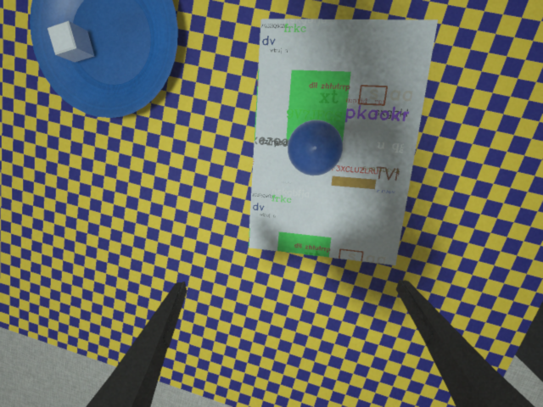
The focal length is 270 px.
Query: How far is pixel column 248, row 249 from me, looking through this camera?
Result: 26.7cm
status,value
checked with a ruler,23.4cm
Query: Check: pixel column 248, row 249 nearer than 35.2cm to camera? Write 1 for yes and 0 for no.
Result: 1
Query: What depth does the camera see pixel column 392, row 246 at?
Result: 20.7cm
